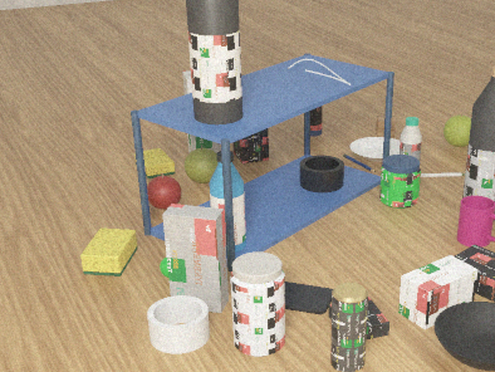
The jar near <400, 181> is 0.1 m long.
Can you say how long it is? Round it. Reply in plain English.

The overall length of the jar near <400, 181> works out to 0.1 m.

